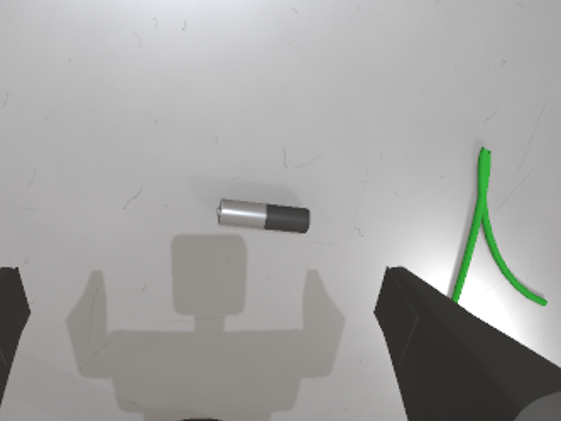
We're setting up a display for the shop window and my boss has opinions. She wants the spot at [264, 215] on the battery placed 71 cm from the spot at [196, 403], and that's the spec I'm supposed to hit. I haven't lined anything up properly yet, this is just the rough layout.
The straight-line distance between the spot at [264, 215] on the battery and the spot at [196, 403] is 18 cm.
